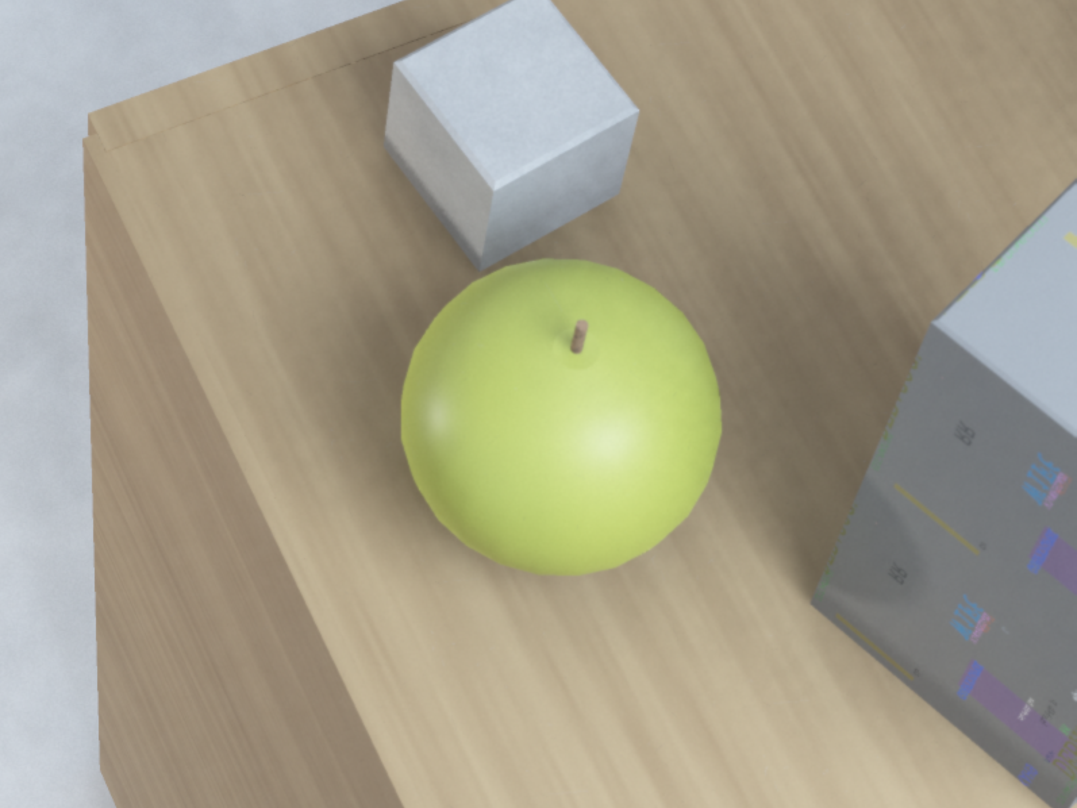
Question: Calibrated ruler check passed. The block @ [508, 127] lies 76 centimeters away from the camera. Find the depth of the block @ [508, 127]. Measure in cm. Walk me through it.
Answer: Depth ~ 76.0 cm (given)
No estimate is needed, so the answer is 76.0 cm.
